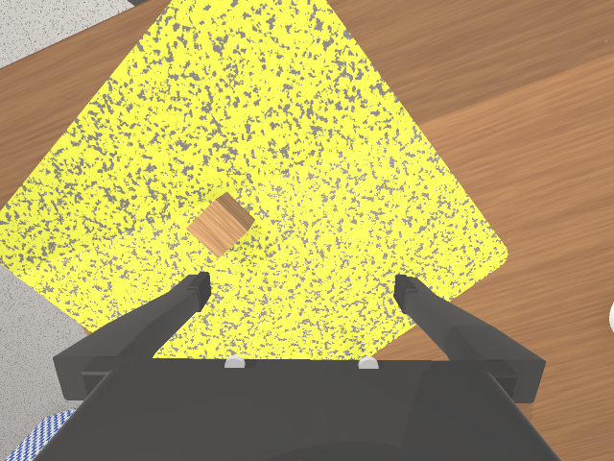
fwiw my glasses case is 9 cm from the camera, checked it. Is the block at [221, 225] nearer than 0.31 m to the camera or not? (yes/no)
yes

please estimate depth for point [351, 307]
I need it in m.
0.307 m.

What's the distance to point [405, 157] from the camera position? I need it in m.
Estimated at 0.26 m.

